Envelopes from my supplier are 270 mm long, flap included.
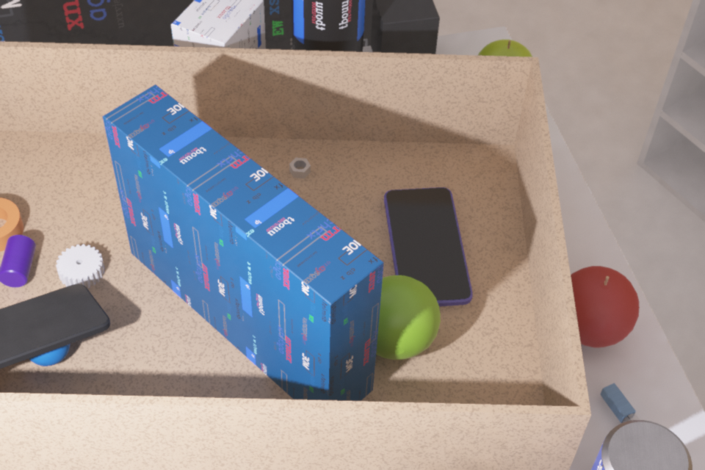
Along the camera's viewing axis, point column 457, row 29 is 2607 mm out.
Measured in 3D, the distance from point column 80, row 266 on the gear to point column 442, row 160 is 385 mm.
